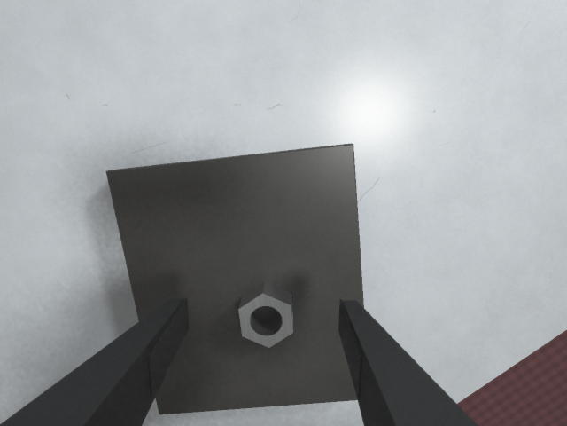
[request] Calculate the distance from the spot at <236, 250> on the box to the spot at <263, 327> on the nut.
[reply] roughly 5.3 centimetres
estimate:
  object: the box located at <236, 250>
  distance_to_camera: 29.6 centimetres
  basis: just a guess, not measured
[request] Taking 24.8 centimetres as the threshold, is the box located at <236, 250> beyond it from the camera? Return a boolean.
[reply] false
